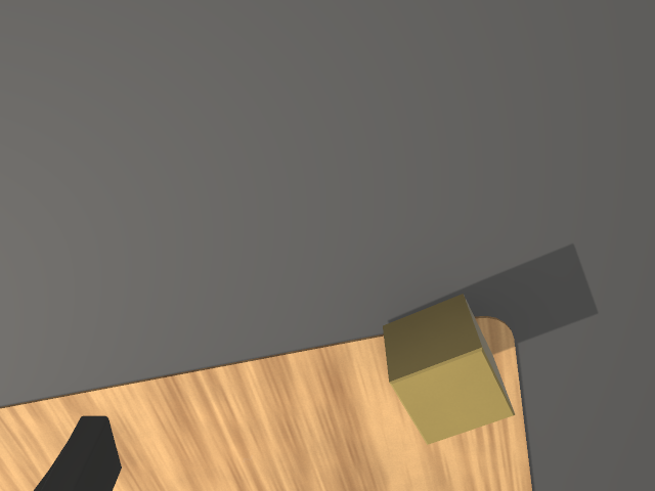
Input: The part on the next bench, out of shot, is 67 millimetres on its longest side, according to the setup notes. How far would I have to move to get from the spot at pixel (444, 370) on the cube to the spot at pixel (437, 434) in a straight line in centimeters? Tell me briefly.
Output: Just about 3.2cm.
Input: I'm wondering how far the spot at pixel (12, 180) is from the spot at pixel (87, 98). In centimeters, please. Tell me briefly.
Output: Looks like 4.7cm.
